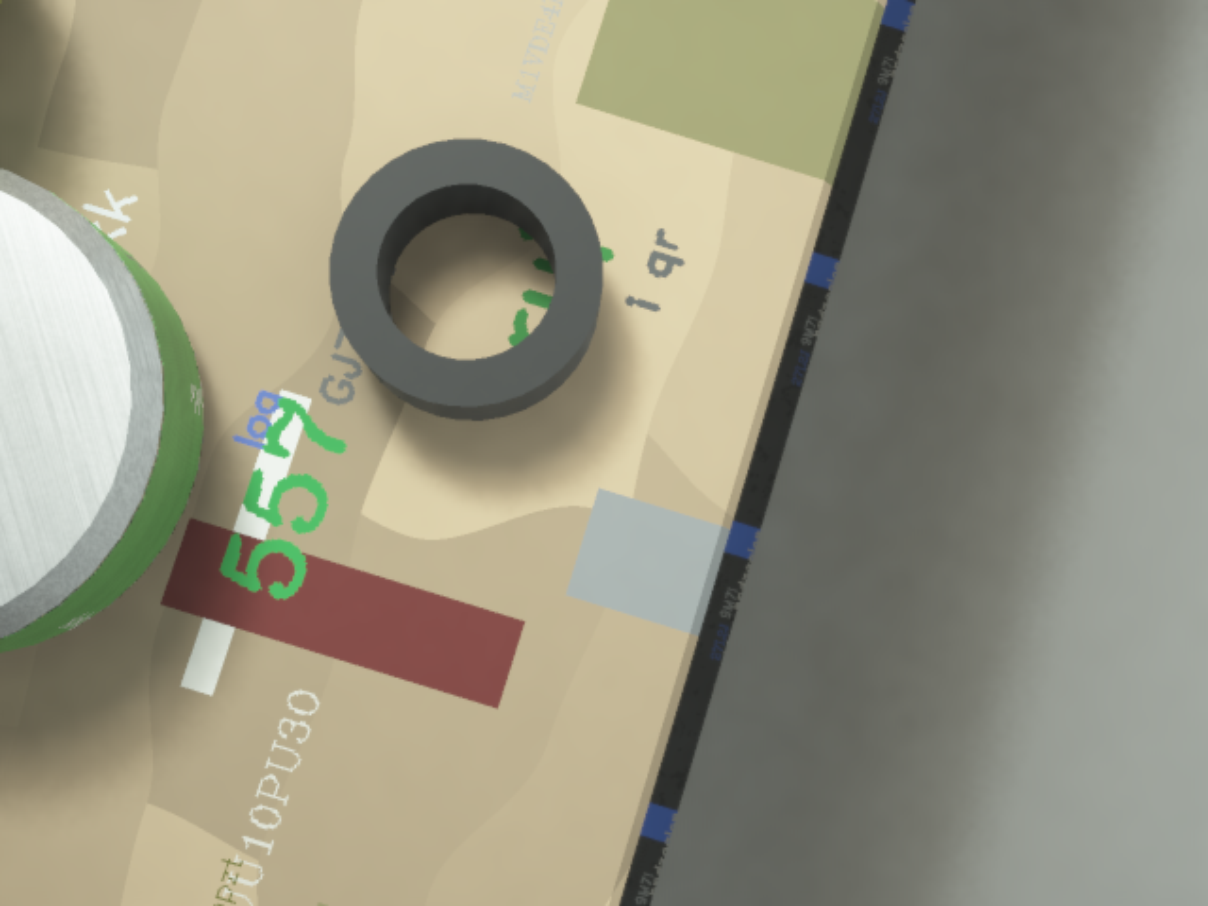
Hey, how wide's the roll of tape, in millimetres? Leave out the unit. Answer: 49
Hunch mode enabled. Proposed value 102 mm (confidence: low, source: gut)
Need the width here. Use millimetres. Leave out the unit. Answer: 49
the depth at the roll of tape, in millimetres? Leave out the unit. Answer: 251
